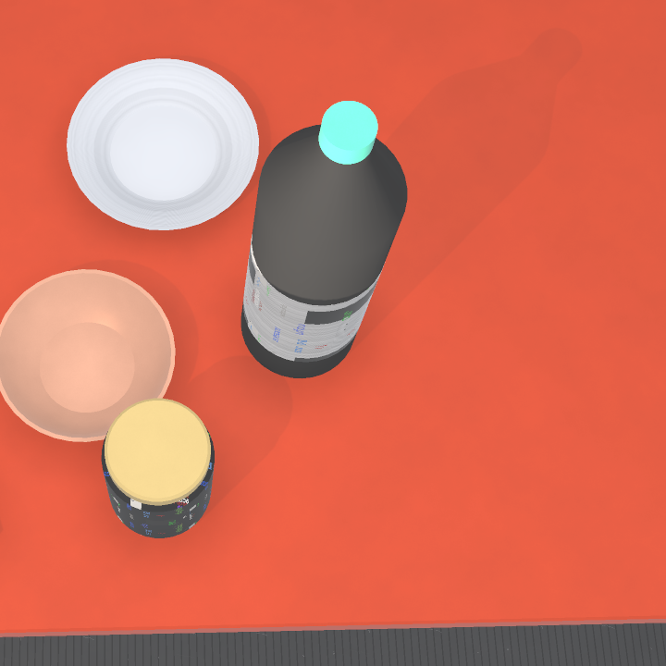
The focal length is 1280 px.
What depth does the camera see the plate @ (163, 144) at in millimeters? Looks like 1021 millimetres.
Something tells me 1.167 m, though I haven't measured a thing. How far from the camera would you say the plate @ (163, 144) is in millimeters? Close to 1021 millimetres.
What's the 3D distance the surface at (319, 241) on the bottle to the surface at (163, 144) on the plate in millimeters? Roughly 317 millimetres.
